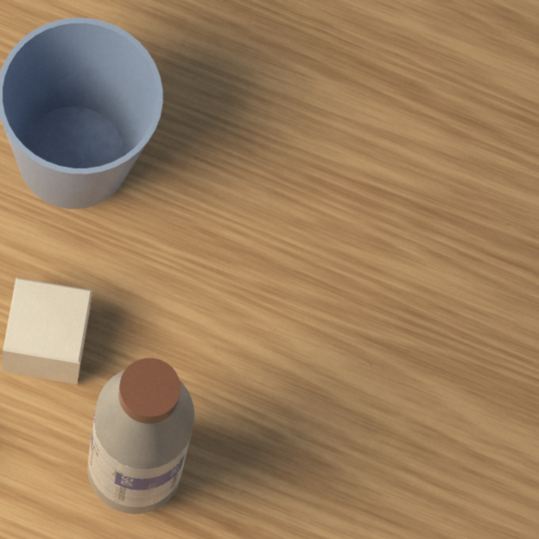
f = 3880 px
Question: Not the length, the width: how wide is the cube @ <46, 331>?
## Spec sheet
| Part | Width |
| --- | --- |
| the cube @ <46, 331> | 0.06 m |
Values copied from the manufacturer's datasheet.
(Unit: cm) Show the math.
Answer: Real size ~ 6.0 cm (as stated)
Answer: 6.0 cm
